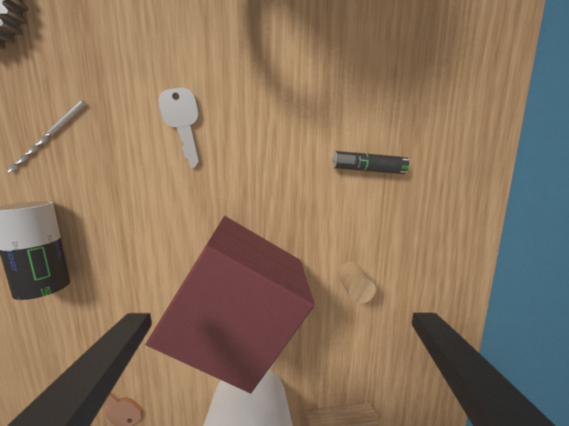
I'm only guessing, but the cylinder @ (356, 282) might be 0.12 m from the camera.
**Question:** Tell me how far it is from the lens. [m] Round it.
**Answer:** Roughly 0.16 m from the viewpoint.

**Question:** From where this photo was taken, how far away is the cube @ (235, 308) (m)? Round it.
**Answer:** That's 0.12 m.

